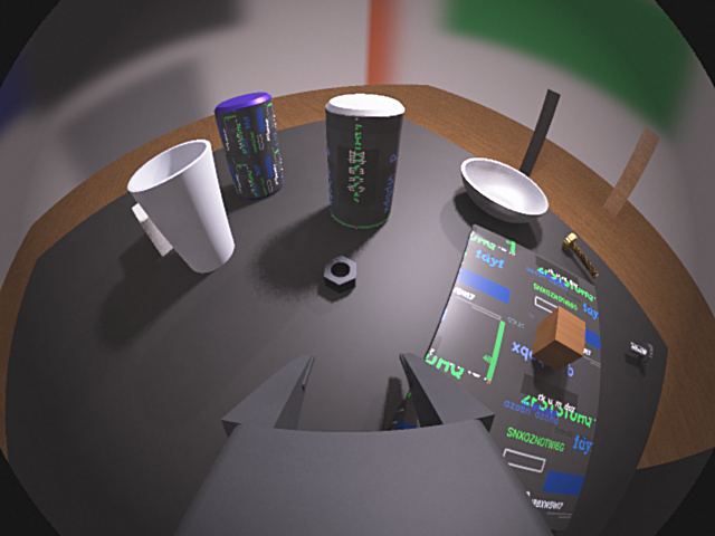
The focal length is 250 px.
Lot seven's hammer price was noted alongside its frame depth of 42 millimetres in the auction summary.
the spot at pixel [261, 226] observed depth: 253 millimetres
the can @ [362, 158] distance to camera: 185 millimetres
